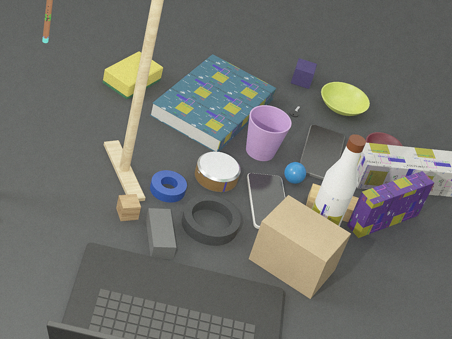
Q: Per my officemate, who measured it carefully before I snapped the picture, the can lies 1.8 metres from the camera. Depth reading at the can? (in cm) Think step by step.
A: Depth ≈ 180.0 cm, as given
Answer: 180.0 cm
